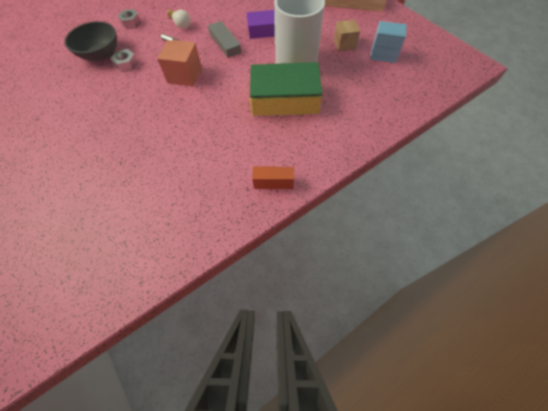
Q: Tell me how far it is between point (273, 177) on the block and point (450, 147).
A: 1518 mm
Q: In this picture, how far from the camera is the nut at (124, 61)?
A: 479 mm
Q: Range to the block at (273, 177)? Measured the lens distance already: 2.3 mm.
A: It looks closer to 363 mm, so I'd double-check that 2.3 mm.
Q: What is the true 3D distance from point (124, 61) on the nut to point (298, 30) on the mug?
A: 281 mm
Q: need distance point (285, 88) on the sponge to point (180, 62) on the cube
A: 162 mm
